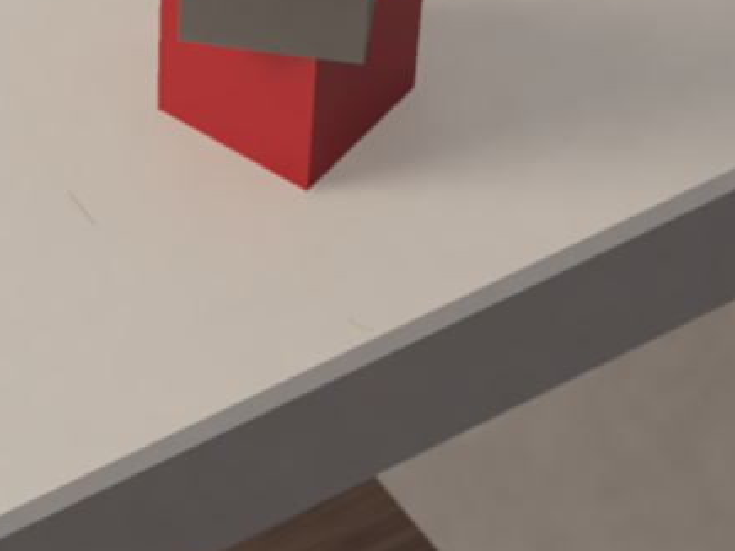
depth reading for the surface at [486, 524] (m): 1.484
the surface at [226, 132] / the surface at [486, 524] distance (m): 0.942
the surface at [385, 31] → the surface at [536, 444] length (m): 0.883
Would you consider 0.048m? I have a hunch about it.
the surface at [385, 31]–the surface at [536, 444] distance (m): 0.883
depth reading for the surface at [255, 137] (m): 0.548
